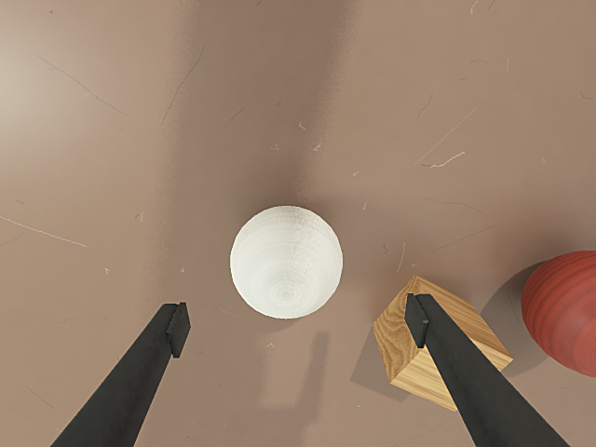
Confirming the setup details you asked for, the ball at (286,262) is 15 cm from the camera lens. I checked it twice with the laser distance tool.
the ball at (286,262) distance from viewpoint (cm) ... 15
